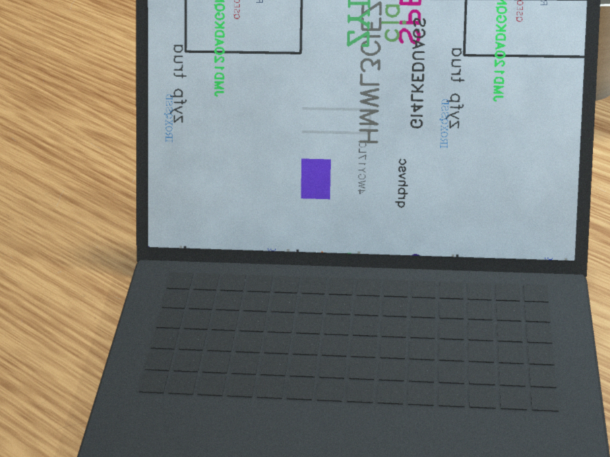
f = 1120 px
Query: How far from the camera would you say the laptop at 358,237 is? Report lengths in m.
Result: 0.793 m
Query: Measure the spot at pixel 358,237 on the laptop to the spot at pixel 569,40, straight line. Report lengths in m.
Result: 0.197 m
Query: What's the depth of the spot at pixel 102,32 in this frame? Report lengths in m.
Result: 1.078 m
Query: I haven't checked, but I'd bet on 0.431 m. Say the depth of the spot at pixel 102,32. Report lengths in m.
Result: 1.078 m
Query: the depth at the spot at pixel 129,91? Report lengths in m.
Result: 0.999 m
